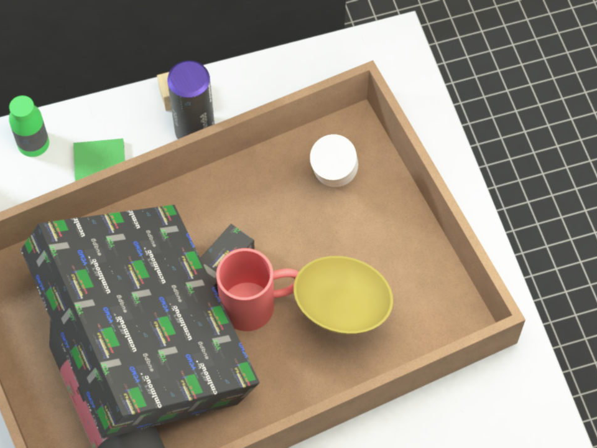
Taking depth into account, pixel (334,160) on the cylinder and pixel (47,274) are 0.38 m apart.
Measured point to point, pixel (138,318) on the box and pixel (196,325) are 0.07 m apart.
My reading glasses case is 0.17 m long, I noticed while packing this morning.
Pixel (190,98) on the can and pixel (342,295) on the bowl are 0.31 m apart.
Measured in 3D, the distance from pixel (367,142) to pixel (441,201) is 0.15 m.
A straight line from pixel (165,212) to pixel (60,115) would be 0.25 m long.
